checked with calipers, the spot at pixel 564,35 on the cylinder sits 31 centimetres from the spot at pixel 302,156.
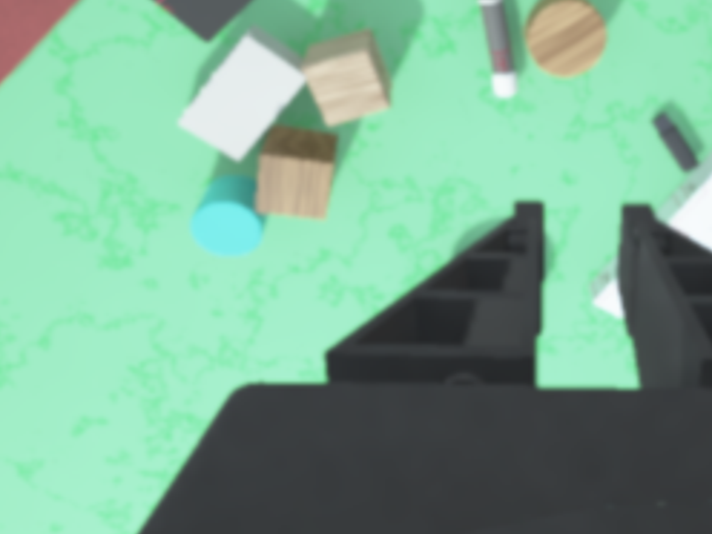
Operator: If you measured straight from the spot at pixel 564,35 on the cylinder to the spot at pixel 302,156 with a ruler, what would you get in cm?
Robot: 31
